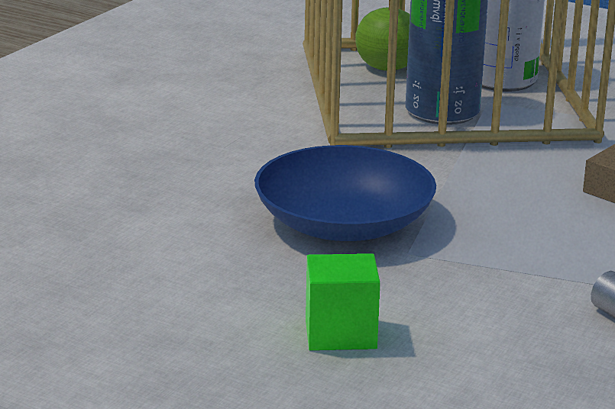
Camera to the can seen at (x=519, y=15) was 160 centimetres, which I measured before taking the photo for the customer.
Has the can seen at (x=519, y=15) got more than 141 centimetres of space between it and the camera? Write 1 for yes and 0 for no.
1
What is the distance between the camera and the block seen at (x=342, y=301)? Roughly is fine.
It's 111 centimetres away.
